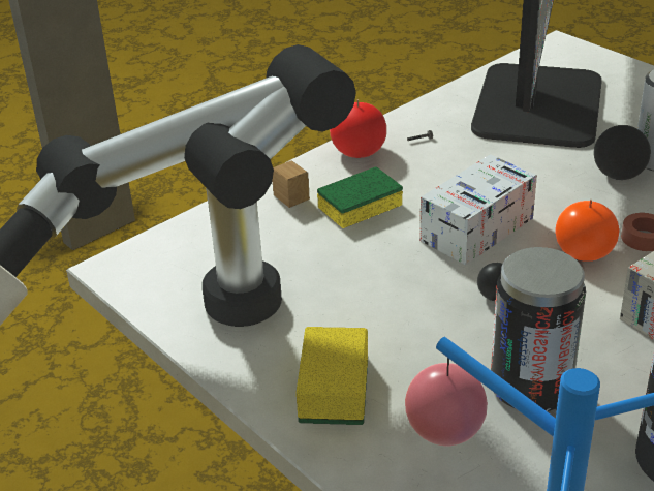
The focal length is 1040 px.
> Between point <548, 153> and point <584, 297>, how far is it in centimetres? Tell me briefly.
roughly 48.2cm
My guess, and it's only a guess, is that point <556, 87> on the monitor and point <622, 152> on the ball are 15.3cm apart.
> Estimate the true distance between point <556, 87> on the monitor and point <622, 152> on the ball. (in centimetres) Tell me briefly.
Roughly 26.3cm in a straight line.
